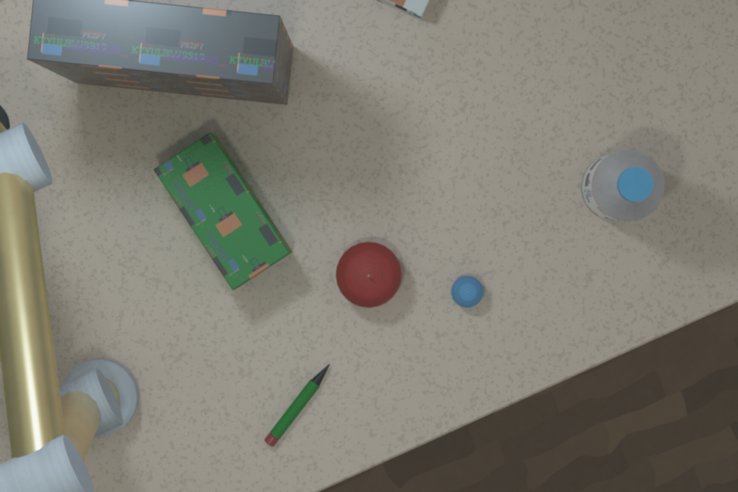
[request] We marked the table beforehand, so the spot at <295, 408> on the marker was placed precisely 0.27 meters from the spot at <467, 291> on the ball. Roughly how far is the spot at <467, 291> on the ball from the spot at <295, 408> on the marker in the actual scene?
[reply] That's given as 0.27 meters.
